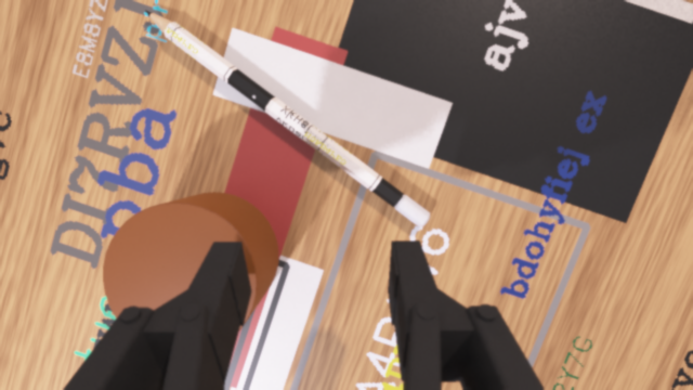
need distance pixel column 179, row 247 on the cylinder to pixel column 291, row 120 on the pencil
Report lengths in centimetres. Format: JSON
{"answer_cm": 6.7}

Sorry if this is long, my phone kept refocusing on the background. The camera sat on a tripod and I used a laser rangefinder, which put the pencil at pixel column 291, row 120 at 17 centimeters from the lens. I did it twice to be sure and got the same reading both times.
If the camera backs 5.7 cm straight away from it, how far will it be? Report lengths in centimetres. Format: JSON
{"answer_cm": 22.7}

